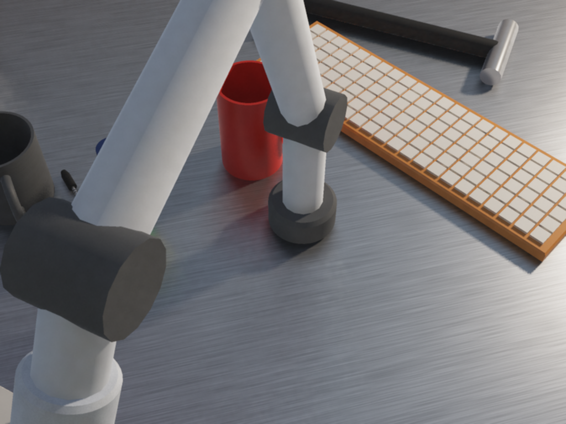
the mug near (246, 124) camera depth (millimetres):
751
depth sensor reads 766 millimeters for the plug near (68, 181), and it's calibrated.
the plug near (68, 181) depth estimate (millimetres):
766
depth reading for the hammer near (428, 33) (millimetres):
911
